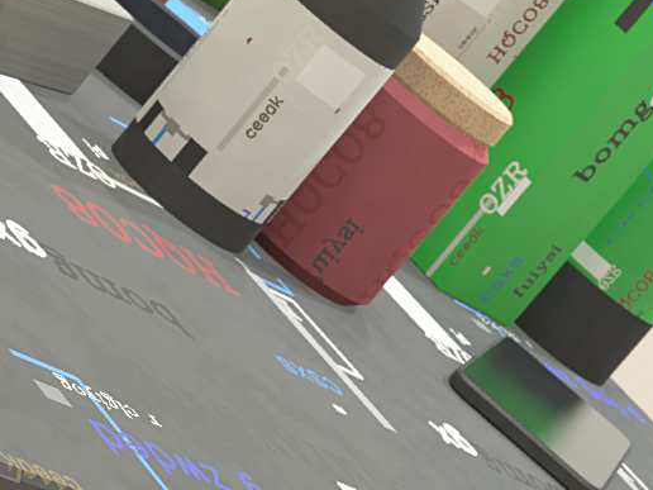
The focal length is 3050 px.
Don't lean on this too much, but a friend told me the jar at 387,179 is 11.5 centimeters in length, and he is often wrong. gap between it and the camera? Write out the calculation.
True size ≈ 10.7 cm
Edges: (303, 282), (473, 76)
Apparent size = sqrt((473 - 303)^2 + (282 - 76)^2) = 267 px
Distance from the camera = focal length * true size / apparent size = 3050 * 10.7 / 267 = 122.2 cm
